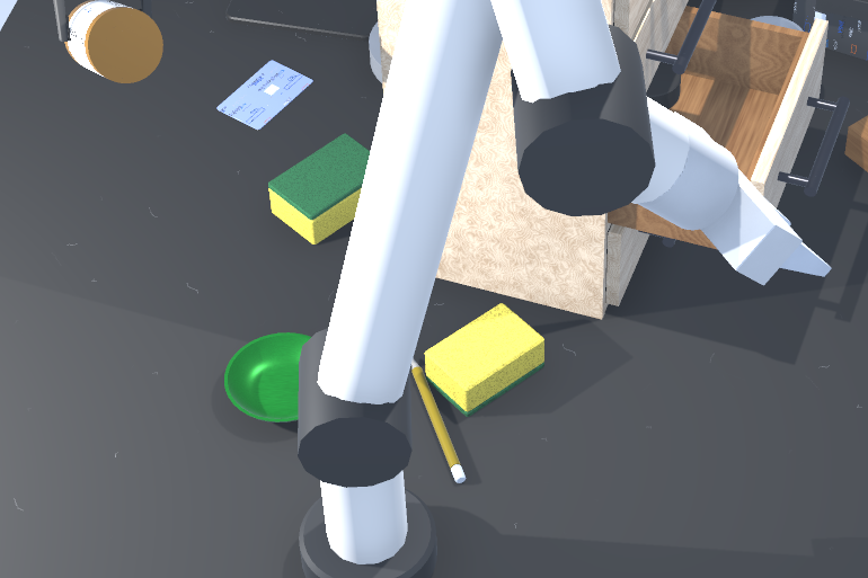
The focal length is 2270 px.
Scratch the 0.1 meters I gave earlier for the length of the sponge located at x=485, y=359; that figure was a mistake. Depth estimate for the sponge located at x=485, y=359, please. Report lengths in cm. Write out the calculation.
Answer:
Actual span ≈ 9.8 cm
Endpoints: (437, 390), (531, 328)
Span in the image = √((531 - 437)² + (390 - 328)²) = 113 px
Distance = focal length · actual span / span in the image = 2270 · 9.8 / 113 = 196.9 cm
